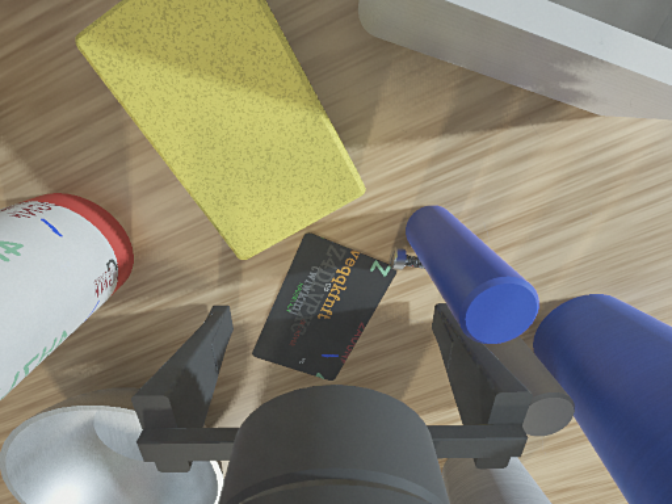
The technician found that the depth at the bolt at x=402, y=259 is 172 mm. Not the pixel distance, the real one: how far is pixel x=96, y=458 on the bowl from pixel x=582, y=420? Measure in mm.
roughly 284 mm
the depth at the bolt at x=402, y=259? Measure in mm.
172 mm
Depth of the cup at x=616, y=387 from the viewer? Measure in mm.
roughly 148 mm
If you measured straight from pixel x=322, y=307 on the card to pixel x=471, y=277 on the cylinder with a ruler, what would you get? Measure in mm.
roughly 102 mm
